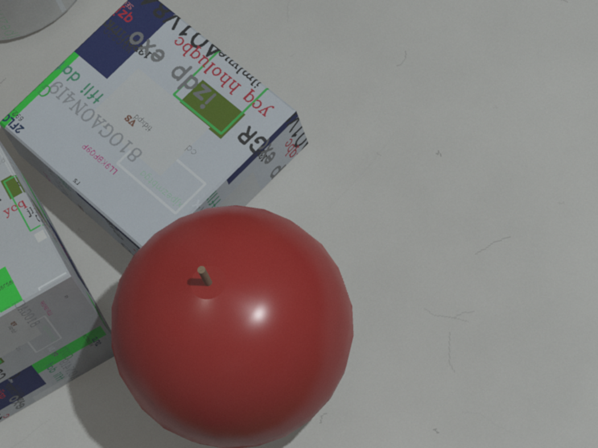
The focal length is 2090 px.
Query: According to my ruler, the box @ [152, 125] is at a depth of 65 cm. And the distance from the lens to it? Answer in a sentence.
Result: It's 65 cm, as stated.
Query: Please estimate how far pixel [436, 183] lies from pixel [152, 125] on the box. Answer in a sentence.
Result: I get 9 cm.
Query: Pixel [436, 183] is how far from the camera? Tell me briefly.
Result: Depth: 65.1 cm.
